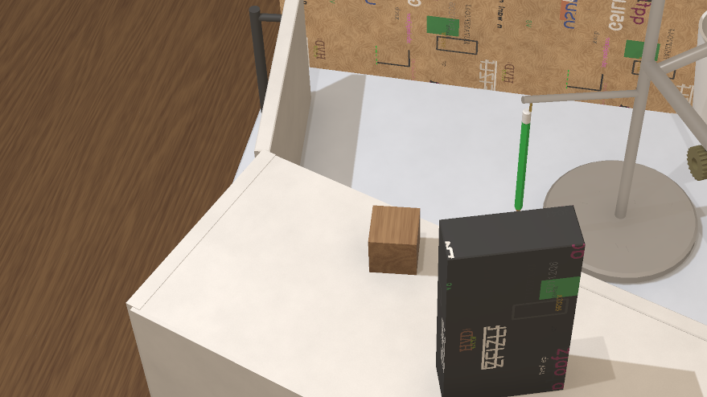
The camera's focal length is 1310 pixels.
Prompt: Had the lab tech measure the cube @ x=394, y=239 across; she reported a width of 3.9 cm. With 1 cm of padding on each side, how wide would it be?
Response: 5.9 cm

